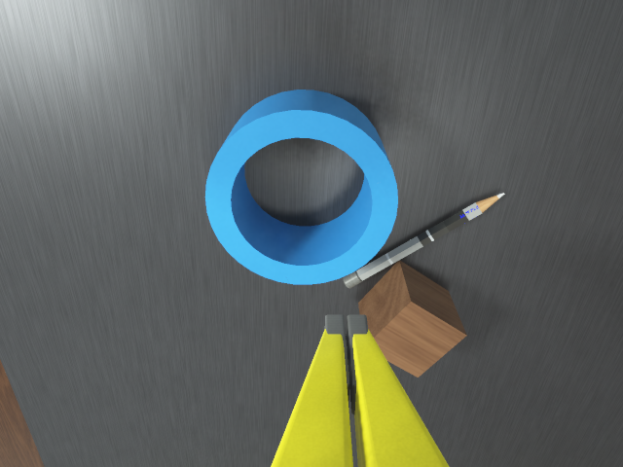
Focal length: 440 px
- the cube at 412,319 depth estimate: 27.5 centimetres
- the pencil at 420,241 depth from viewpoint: 29.1 centimetres
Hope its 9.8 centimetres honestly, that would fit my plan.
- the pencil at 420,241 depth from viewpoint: 29.1 centimetres
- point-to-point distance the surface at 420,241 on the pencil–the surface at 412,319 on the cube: 5.2 centimetres
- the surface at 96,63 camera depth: 24.8 centimetres
